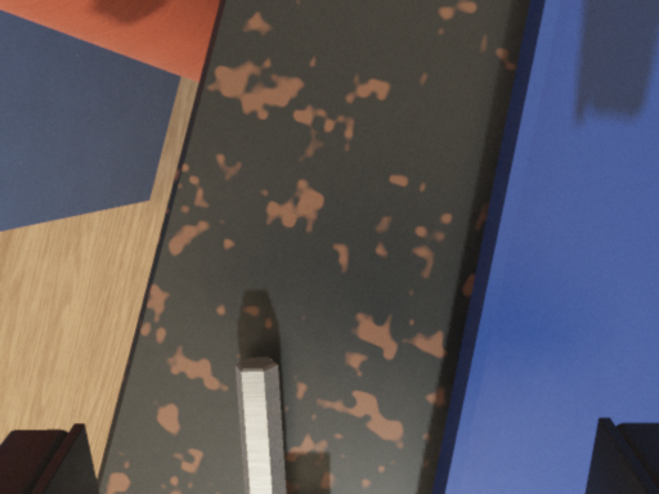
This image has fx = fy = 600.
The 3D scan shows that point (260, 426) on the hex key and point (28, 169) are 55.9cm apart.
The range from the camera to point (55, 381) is 102.2cm.
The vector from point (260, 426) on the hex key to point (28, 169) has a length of 55.9cm.
